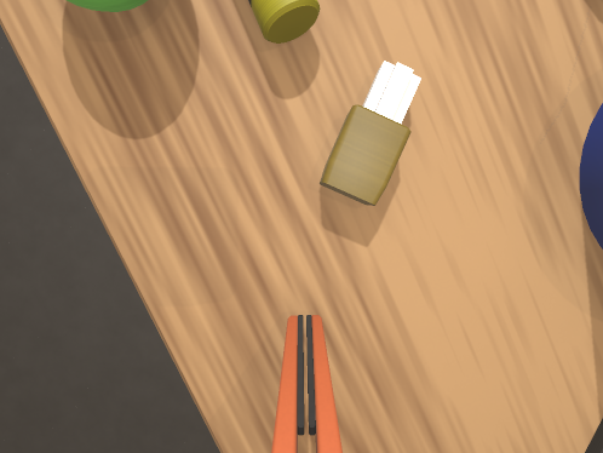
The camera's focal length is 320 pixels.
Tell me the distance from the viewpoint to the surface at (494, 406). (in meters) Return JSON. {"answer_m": 0.107}
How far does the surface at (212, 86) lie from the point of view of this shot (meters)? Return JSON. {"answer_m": 0.098}
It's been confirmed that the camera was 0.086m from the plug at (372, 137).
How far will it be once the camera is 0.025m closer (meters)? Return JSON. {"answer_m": 0.061}
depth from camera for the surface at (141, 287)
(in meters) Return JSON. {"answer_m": 0.102}
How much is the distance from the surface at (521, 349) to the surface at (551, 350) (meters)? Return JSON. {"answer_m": 0.01}
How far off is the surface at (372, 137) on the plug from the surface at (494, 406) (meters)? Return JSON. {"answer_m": 0.099}
